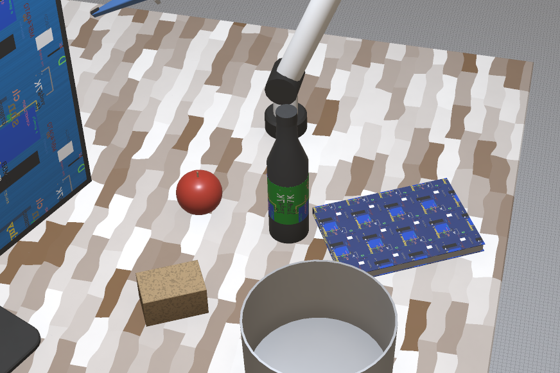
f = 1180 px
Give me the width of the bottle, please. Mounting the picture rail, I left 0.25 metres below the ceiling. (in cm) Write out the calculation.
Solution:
Distance from the camera ≈ 167.4 cm
Edge pixels: (267, 173), (308, 173)
Span in the image = 308 - 267 = 41 px
Real span = distance from the camera * span in the image / focal length = 167.4 * 41 / 1180 = 5.8 cm
